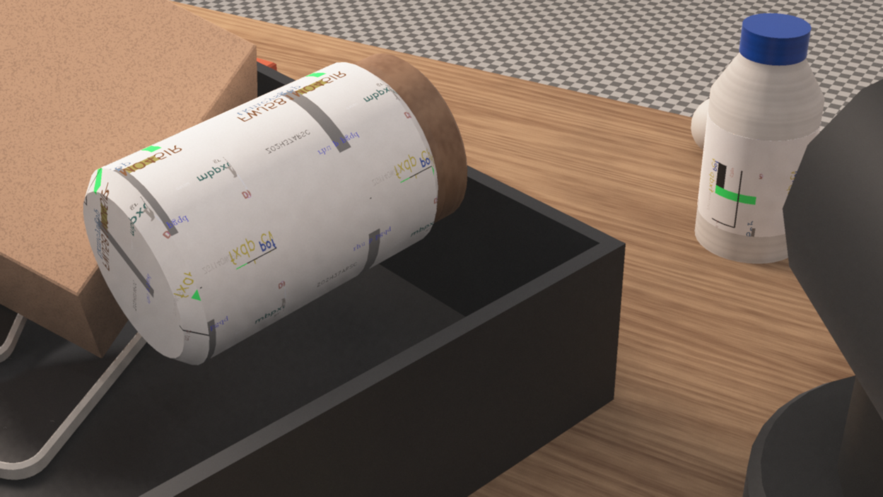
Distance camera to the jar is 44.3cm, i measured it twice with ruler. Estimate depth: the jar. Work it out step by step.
Depth: about 44.3 cm (given)
So the depth is 44.3 cm.
